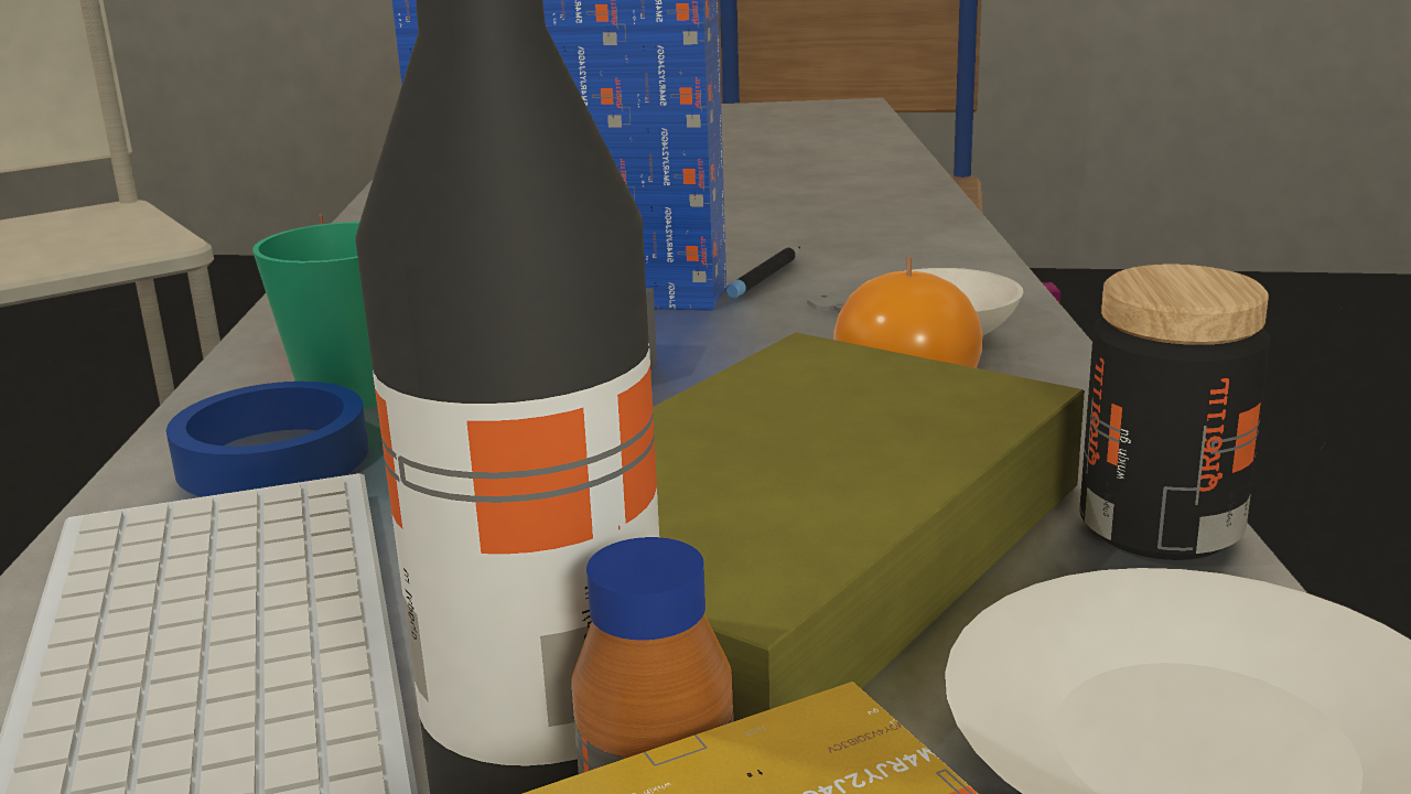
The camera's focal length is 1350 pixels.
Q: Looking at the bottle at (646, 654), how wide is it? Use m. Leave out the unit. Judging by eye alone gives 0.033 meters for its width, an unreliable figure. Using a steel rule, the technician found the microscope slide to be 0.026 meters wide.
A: 0.037
